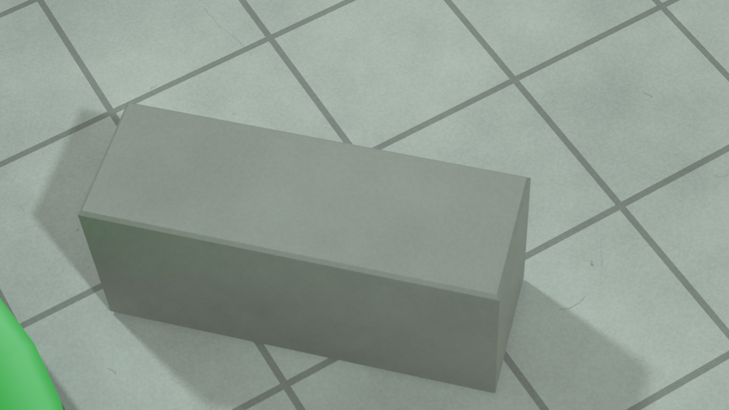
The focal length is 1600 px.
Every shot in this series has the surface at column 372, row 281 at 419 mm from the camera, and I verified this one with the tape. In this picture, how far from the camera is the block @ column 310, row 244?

That's 421 mm.

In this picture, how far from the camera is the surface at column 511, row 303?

That's 448 mm.

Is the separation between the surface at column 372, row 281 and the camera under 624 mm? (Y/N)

Y

